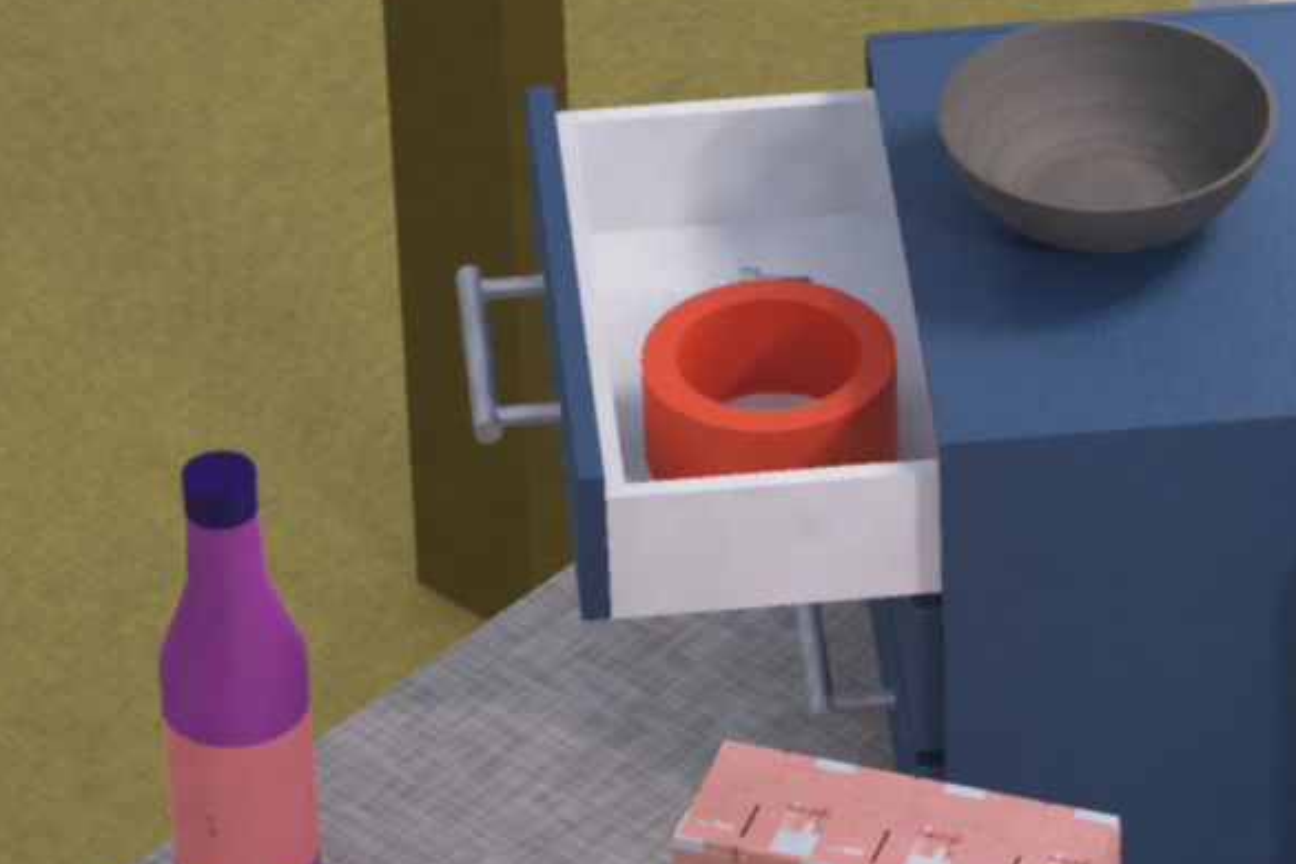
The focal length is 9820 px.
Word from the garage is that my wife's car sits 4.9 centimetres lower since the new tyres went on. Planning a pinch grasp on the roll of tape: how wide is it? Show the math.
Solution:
Distance ≈ 397.4 cm
Edges: (644, 385), (896, 365)
Size in pixels = √((896 − 644)² + (385 − 365)²) = 253 px
True size = distance × size in pixels ÷ focal length = 397.4 × 253 ÷ 9820 = 10.2 cm
